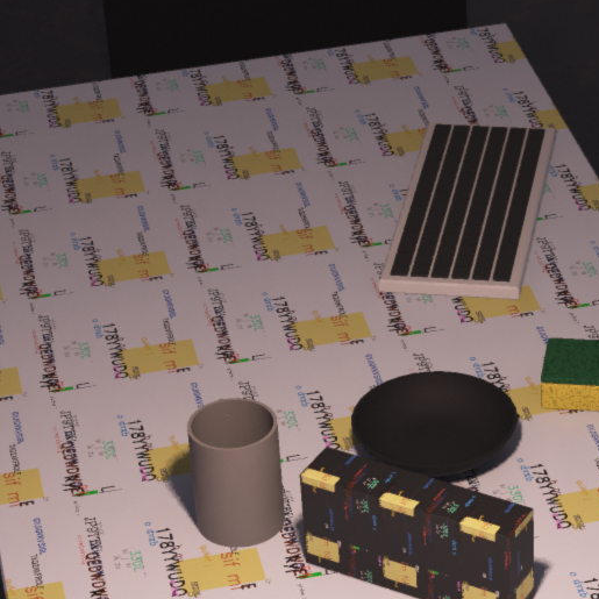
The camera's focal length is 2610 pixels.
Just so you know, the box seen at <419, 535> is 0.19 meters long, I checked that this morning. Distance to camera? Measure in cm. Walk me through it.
True size ≈ 19.0 cm (given)
Edges: (301, 502), (533, 571)
Size in pixels = sqrt((533 - 301)^2 + (571 - 502)^2) = 242 px
Distance = focal length * true size / size in pixels = 2610 * 19.0 / 242 = 204.9 cm
